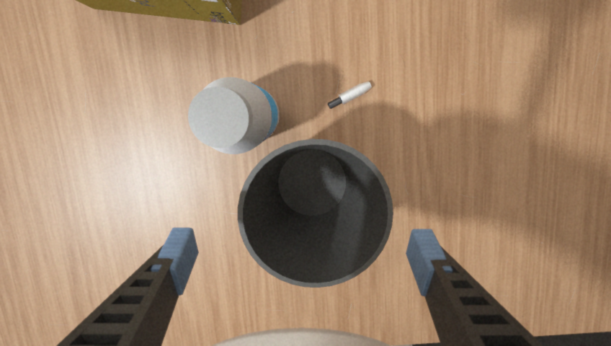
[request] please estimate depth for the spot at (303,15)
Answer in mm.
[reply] 236
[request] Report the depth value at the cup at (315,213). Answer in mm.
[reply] 262
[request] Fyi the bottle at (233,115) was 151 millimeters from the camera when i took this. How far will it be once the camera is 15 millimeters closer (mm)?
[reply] 136
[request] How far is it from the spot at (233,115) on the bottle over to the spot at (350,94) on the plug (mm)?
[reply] 111
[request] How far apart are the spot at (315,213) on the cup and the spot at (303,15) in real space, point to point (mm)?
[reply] 150
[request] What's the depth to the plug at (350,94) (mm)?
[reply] 233
